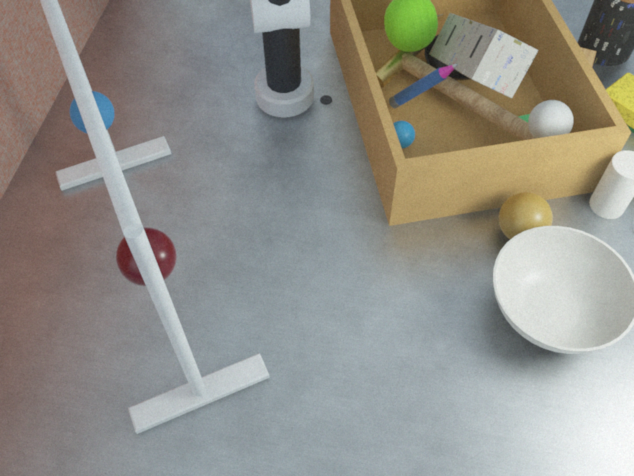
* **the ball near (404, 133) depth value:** 955 millimetres
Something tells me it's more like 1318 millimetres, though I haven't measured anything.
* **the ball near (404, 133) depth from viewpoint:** 955 millimetres
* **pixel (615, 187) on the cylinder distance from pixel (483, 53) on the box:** 240 millimetres
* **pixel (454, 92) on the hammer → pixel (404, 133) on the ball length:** 109 millimetres
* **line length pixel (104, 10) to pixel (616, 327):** 947 millimetres
